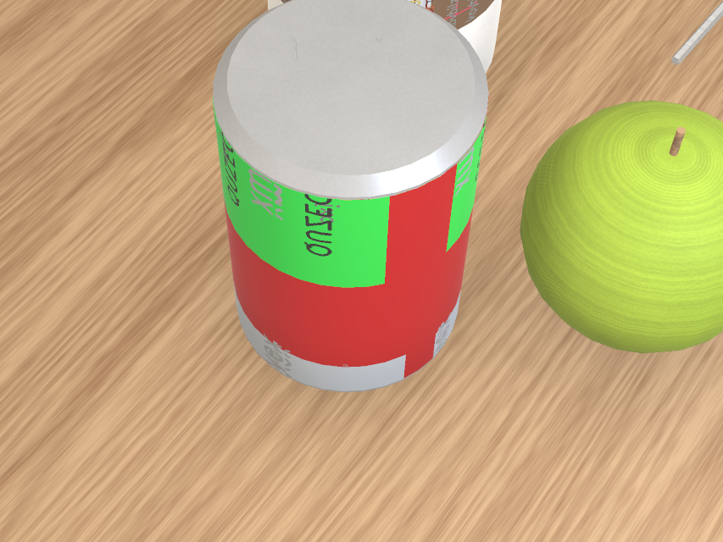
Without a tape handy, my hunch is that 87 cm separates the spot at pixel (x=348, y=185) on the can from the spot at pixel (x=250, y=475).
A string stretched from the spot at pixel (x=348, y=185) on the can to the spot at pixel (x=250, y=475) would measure 12 cm.
